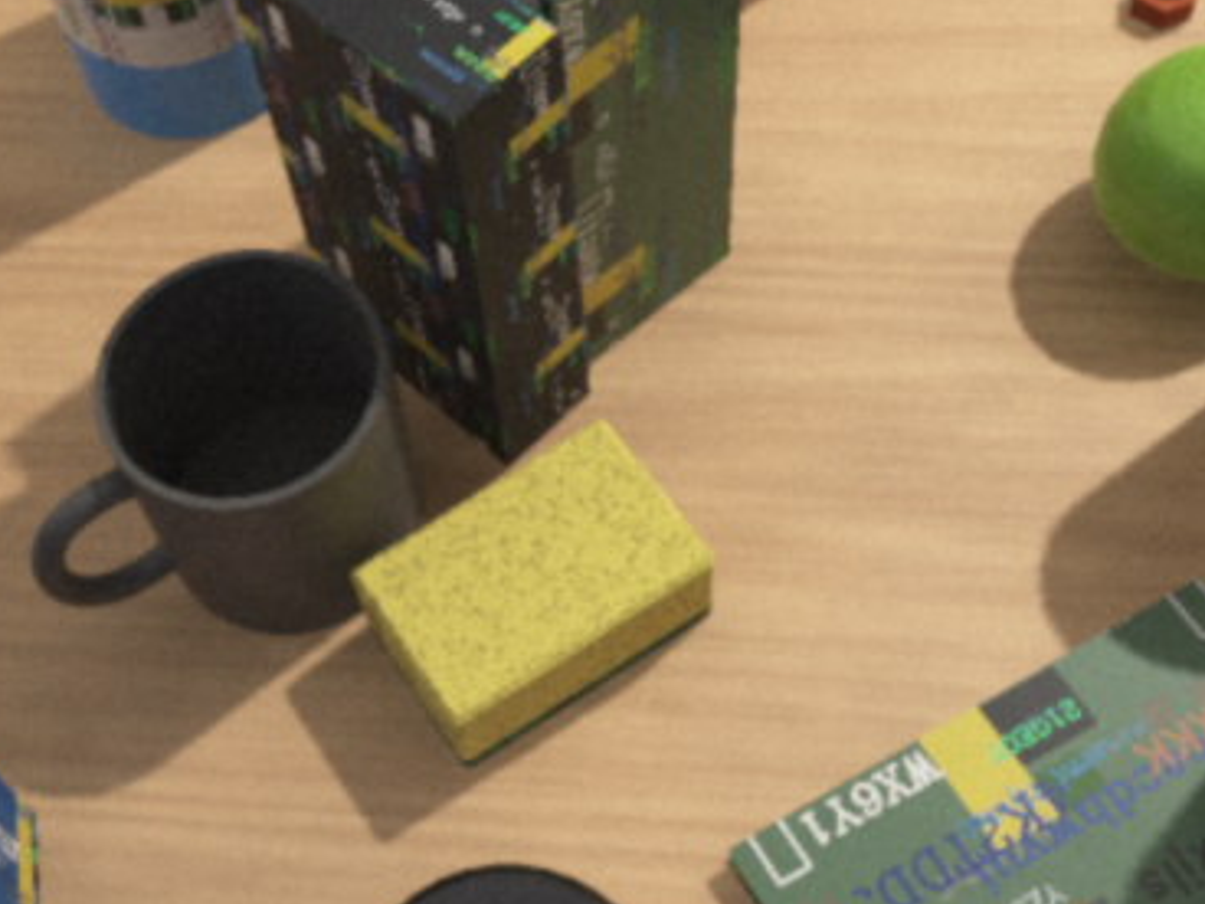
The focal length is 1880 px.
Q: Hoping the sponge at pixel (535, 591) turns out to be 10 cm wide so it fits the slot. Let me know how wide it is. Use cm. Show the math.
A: Depth ~ 53.3 cm
Edges: (404, 675), (668, 505)
Span in the image = sqrt((668 - 404)**2 + (675 - 505)**2) = 314 px
True span = depth * span in the image / focal length = 53.3 * 314 / 1880 = 8.9 cm
